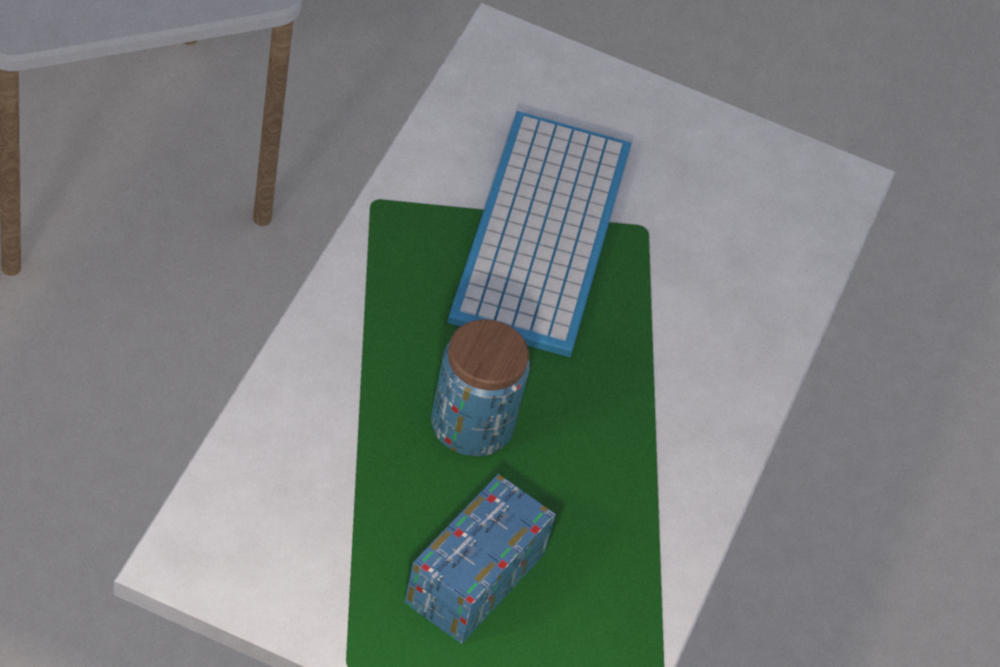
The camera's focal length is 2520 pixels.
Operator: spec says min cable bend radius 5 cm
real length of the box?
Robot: 15 cm
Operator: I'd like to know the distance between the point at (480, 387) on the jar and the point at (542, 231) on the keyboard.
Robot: 31 cm
